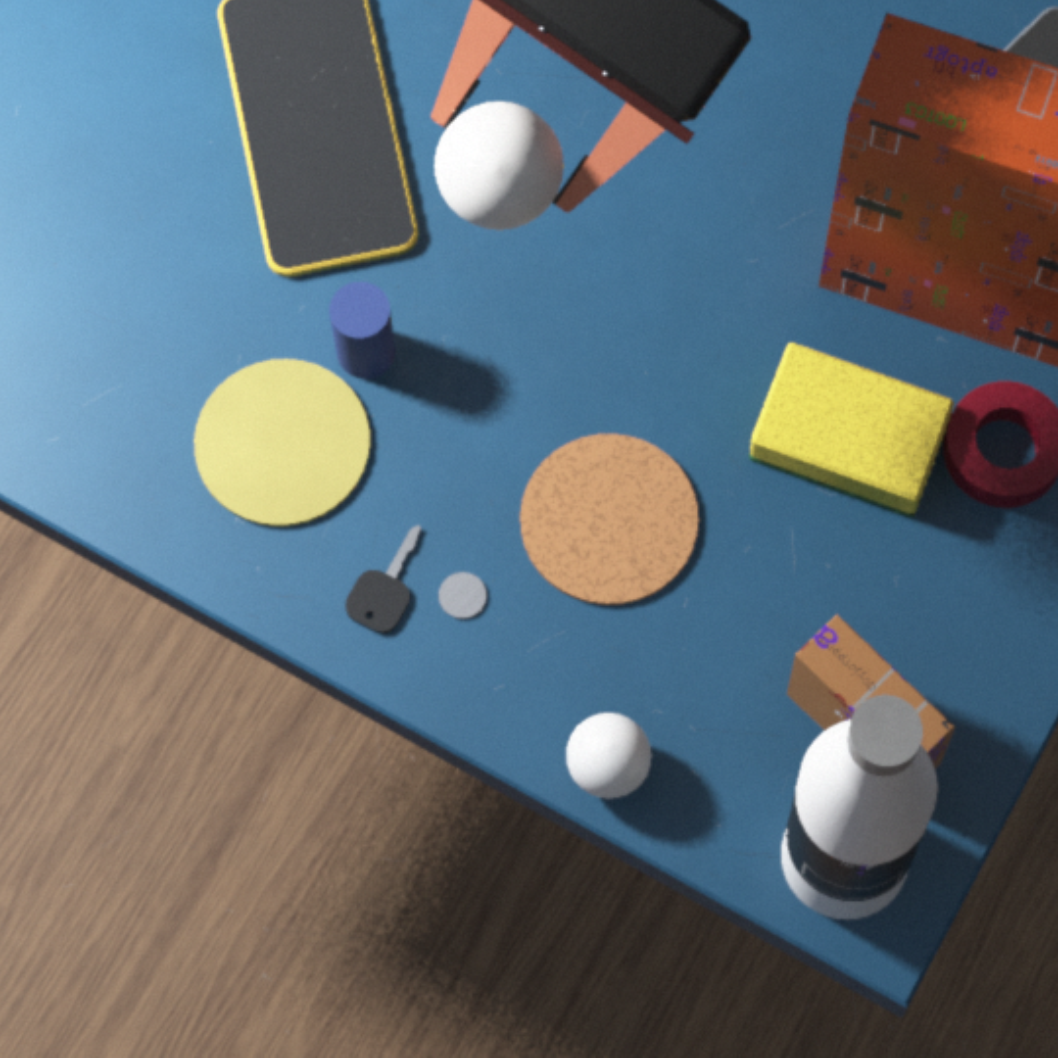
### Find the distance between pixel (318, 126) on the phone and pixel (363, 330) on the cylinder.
14 centimeters

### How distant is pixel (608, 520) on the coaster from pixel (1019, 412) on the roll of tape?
21 centimeters

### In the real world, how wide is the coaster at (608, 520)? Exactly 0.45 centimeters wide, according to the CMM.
It looks closer to 9 centimeters, so I'd double-check that 0.45 centimeters.

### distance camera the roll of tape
169 centimeters

